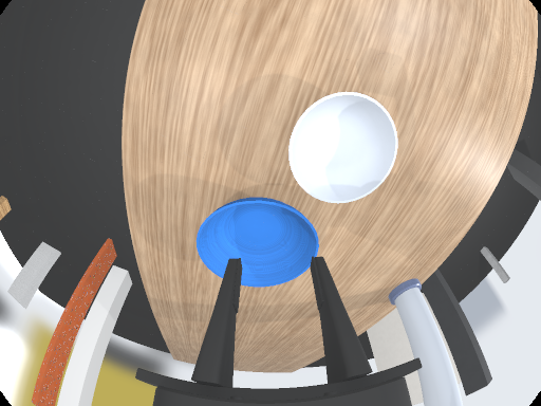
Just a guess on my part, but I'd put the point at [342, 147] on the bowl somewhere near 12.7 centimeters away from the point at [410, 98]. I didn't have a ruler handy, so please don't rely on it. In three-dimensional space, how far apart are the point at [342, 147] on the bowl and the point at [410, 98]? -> approx. 10.9 centimeters
